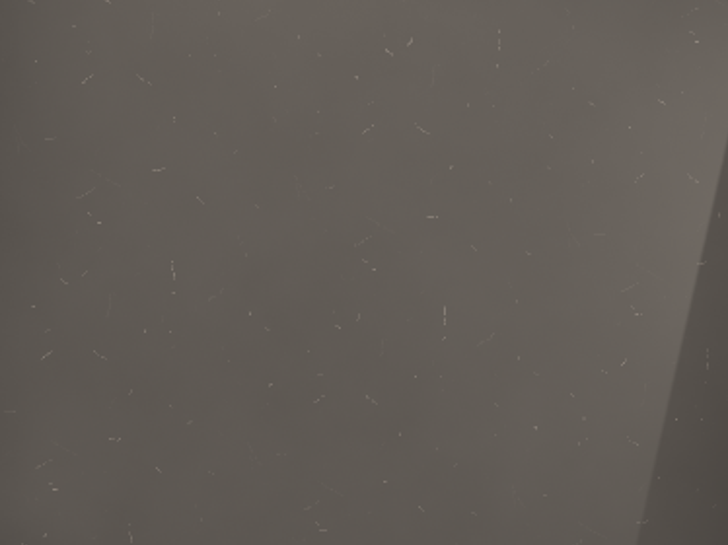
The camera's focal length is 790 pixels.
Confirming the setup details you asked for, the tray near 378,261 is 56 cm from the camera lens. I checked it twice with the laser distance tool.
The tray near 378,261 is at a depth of 56 cm.
